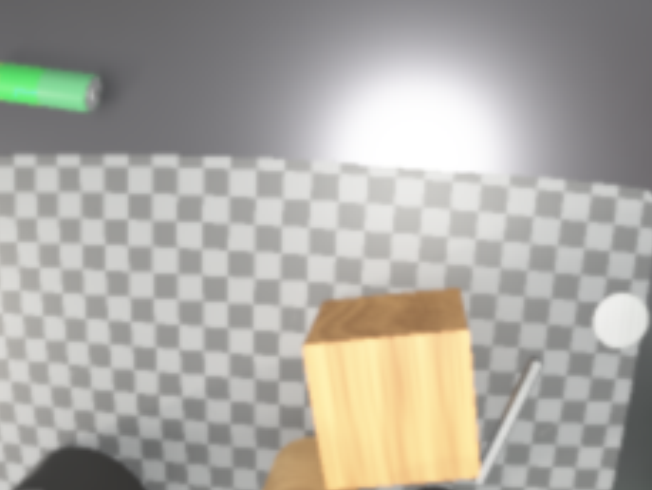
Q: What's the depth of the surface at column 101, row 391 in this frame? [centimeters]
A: Around 30.5 cm.
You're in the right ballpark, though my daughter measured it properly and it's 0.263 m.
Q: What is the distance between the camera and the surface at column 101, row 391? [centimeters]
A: 26.3 cm.
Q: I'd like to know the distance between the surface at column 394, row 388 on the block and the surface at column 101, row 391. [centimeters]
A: Around 12.2 cm.
